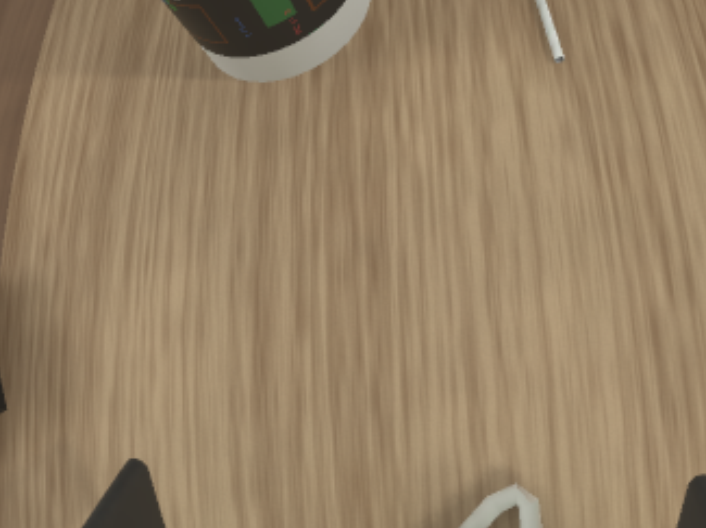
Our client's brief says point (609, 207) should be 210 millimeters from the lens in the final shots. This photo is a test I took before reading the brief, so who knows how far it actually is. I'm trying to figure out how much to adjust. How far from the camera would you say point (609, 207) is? 161 millimeters
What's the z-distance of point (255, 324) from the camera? 180 millimeters
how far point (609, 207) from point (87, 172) 170 millimeters
